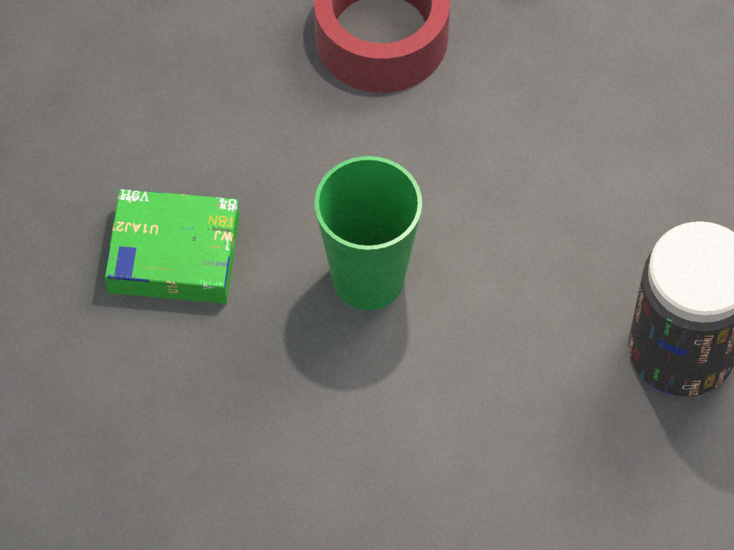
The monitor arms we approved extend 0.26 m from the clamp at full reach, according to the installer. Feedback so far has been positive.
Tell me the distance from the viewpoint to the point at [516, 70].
1.86 m
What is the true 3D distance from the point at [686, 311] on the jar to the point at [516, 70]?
0.32 m
